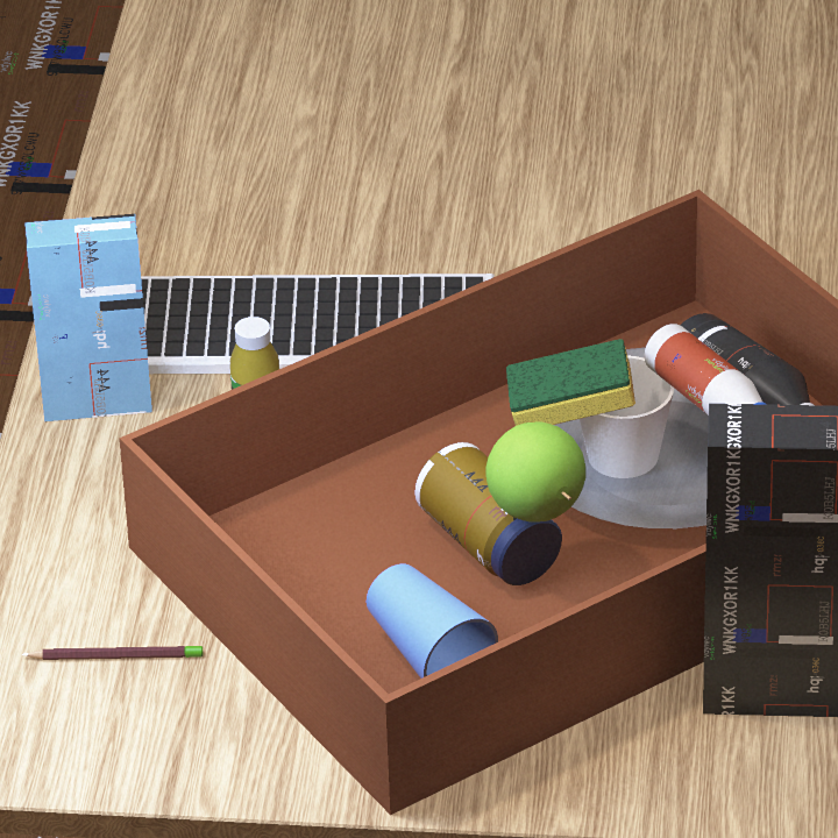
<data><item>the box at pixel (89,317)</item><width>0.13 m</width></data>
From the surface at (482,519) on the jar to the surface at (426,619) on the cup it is 0.19 m.
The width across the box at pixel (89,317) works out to 0.13 m.
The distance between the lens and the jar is 5.09 m.
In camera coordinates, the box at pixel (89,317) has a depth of 5.29 m.
